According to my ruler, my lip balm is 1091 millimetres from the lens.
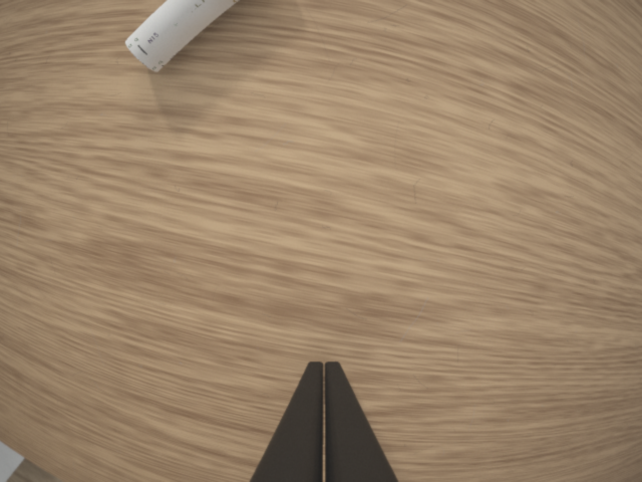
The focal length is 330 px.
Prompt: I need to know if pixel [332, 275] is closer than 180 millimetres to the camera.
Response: yes

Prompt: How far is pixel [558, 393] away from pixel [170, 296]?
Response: 247 millimetres

